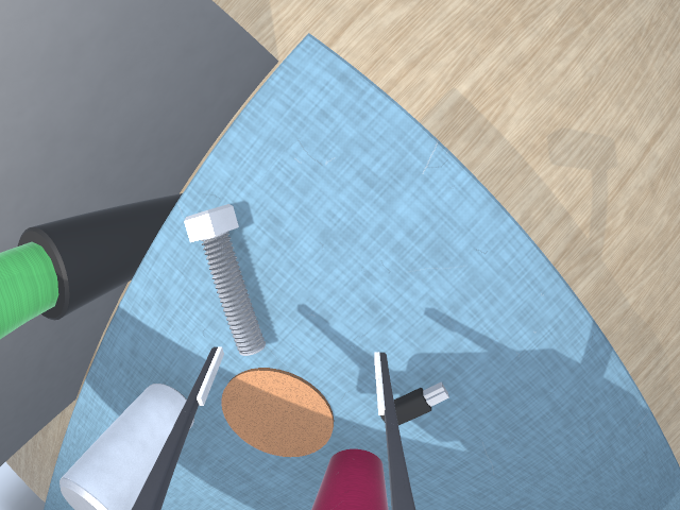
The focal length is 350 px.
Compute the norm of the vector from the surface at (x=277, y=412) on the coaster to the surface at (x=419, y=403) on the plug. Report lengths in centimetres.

11 centimeters.

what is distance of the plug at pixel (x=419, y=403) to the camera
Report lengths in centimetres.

22.3 centimeters.

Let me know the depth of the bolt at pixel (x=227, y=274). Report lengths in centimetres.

20.5 centimeters.

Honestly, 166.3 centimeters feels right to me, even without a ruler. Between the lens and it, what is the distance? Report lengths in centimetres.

20.5 centimeters.

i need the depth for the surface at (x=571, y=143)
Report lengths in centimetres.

87.1 centimeters.

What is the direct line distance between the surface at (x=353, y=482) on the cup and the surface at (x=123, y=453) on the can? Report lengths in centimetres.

16.6 centimeters.

